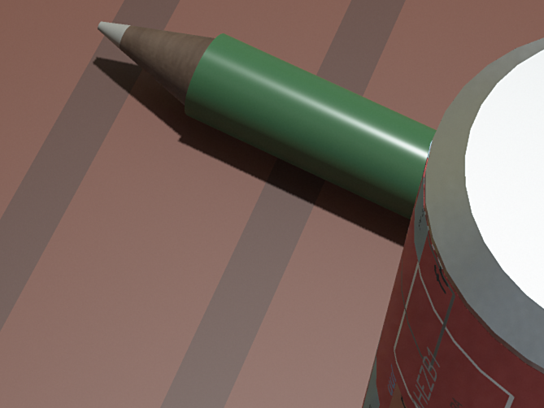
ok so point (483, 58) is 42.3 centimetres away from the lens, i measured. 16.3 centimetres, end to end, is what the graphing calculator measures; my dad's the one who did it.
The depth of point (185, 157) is 40.1 centimetres.
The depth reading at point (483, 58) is 42.3 centimetres.
